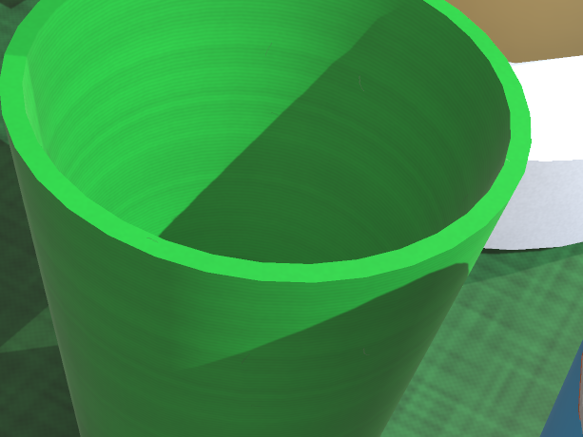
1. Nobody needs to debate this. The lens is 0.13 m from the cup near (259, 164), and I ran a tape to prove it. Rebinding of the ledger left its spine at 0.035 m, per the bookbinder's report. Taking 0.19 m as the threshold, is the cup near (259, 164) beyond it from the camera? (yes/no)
no
